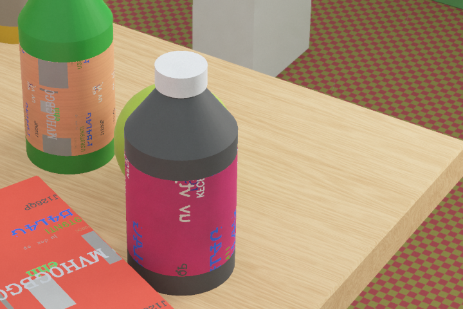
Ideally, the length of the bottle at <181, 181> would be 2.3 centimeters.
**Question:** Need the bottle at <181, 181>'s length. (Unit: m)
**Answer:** 0.15 metres.

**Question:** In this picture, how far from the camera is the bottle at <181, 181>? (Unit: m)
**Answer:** 0.911 metres.

